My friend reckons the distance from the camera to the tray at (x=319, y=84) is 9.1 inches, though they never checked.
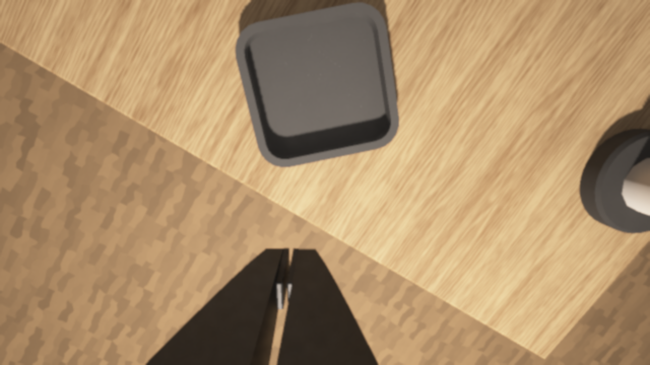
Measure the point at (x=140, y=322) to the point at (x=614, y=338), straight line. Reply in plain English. Taking depth into account, the point at (x=140, y=322) and the point at (x=614, y=338) are 59.7 inches apart.
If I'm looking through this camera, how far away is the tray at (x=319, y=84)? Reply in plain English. The camera depth at the tray at (x=319, y=84) is 10.7 inches.
